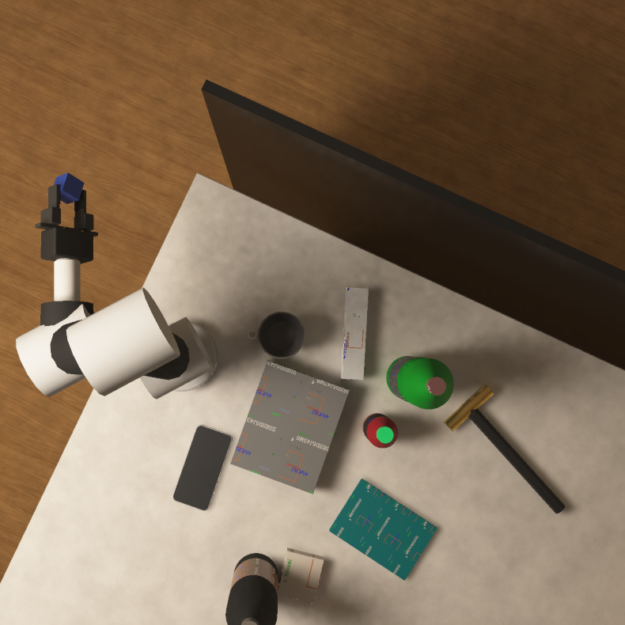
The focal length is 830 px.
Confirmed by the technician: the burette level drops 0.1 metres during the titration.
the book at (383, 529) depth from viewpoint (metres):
1.65
